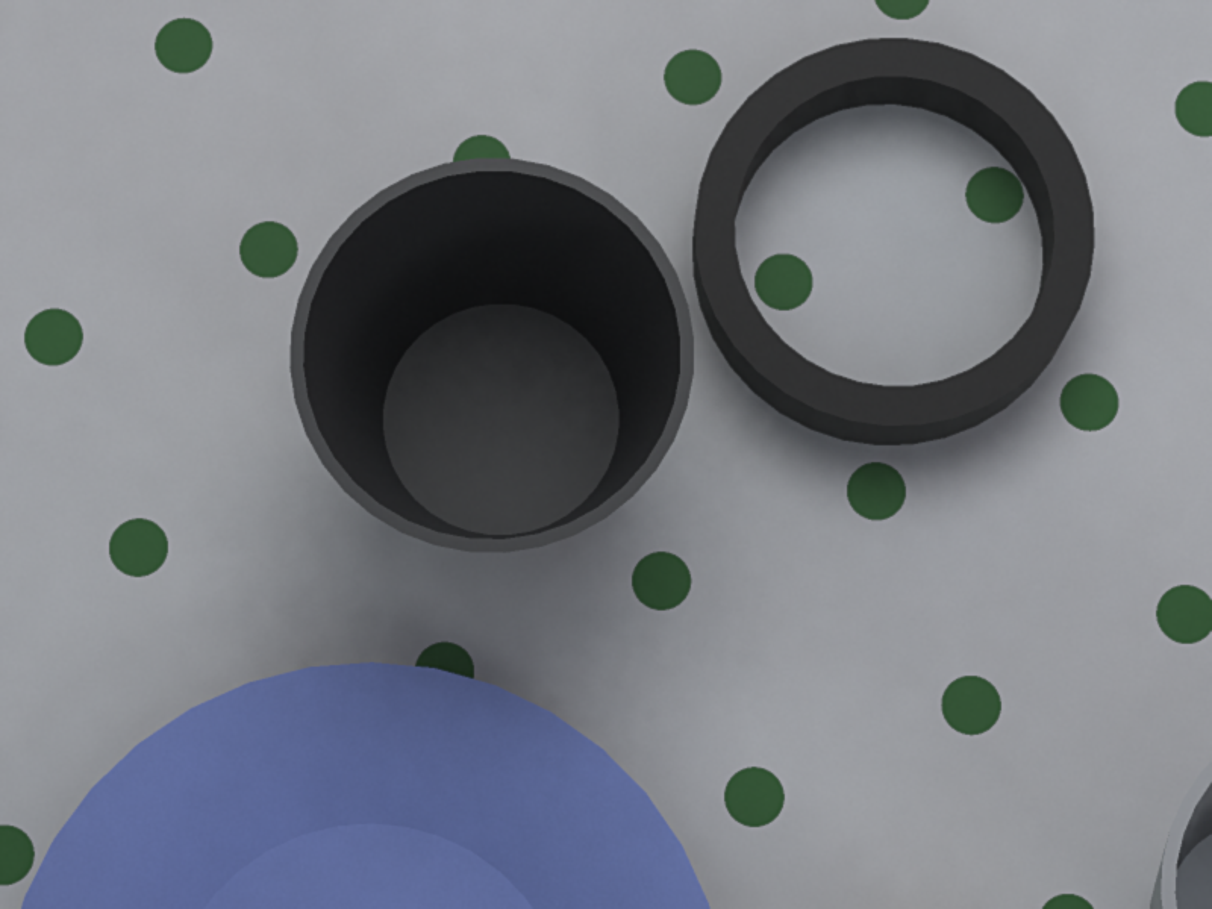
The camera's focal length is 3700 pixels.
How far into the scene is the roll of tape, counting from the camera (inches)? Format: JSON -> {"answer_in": 35.2}
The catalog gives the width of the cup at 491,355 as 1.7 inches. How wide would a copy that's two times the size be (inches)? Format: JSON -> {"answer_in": 3.4}
